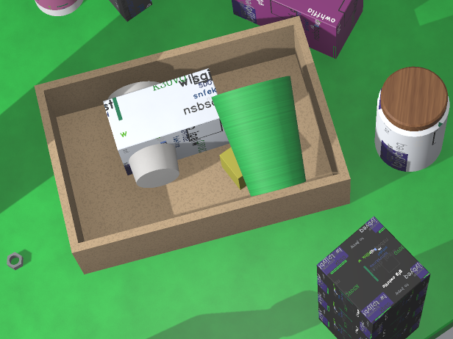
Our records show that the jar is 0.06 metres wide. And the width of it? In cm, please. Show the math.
True size = 6.0 cm (given)
So the width is 6.0 cm.
